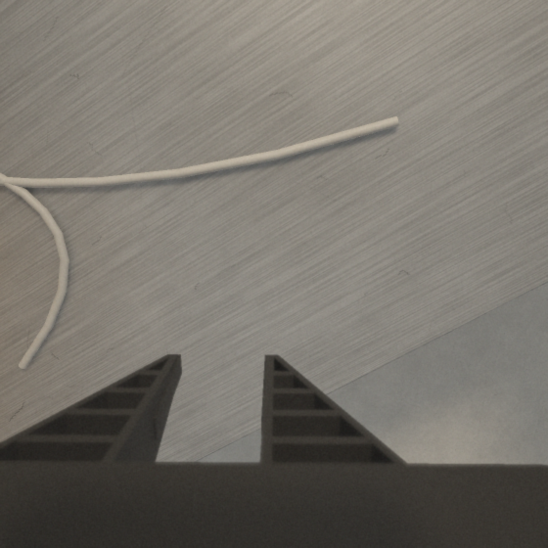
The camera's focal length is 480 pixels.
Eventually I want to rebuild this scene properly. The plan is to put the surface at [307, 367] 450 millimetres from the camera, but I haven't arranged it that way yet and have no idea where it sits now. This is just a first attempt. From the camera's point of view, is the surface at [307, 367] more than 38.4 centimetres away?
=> no
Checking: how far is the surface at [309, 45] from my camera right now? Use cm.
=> Its depth is about 22.6 centimetres.
